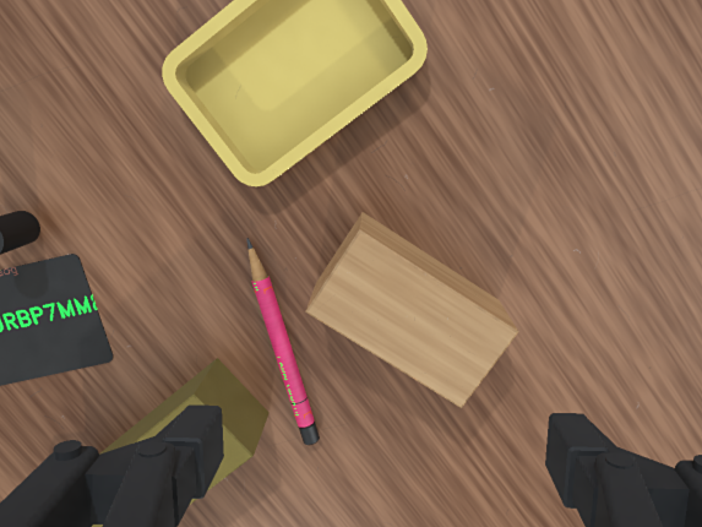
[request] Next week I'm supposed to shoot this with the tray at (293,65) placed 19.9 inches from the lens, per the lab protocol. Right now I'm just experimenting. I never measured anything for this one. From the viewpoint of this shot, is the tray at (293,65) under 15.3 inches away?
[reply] Yes.
